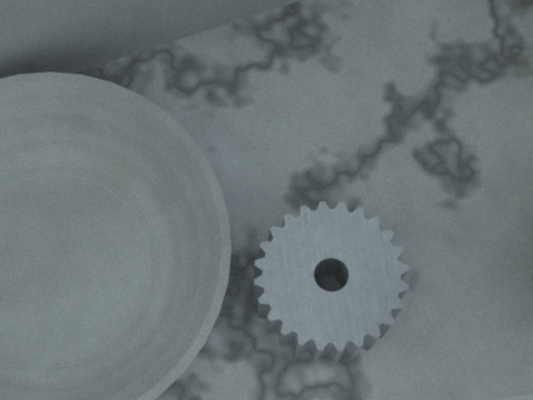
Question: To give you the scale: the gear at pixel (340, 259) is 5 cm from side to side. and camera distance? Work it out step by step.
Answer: True size ≈ 5.0 cm (your figure)
Endpoints: (254, 282), (405, 282)
Size in the image = 405 - 254 = 151 px
Focal length ≈ 1030 px
Distance from the camera = focal length * true size / size in the image = 1030 * 5.0 / 151 = 34.1 cm
